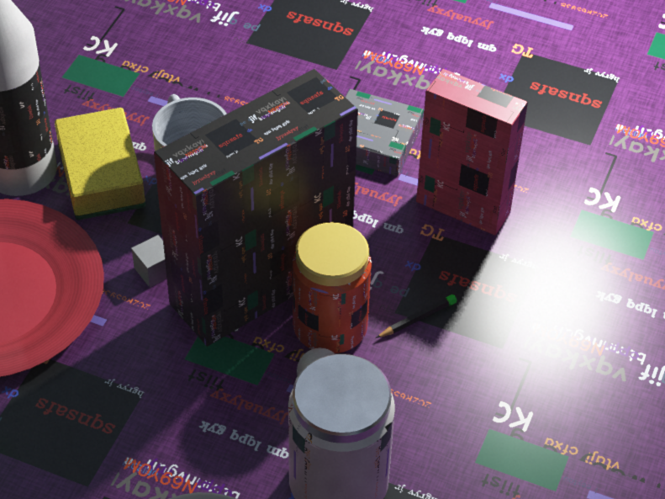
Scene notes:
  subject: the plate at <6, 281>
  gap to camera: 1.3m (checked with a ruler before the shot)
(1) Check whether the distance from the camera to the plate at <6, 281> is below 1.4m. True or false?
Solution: true
